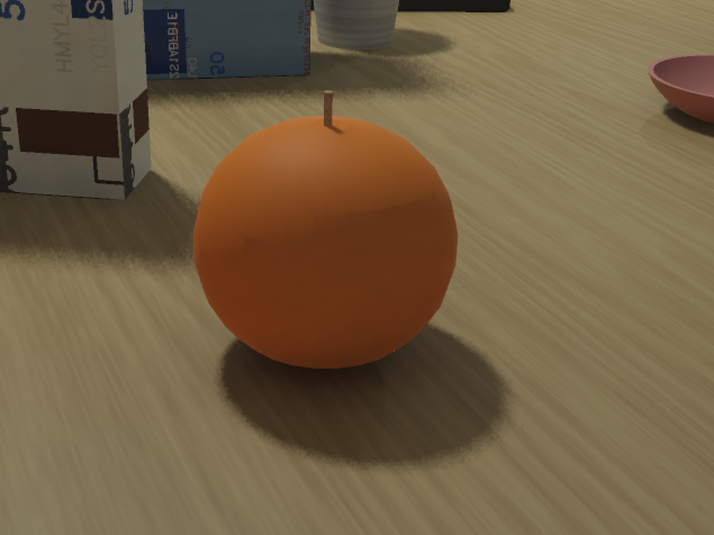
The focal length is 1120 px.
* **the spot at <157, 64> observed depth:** 0.632 m
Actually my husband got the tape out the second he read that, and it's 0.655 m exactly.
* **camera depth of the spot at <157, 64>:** 0.655 m
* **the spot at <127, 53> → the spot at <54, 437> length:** 0.208 m
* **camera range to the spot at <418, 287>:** 0.328 m
